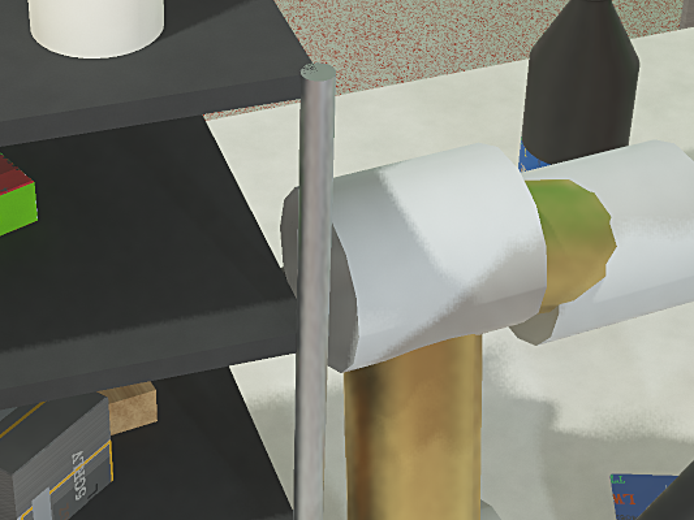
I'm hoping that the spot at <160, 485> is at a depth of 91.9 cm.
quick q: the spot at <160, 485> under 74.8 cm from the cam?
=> No.
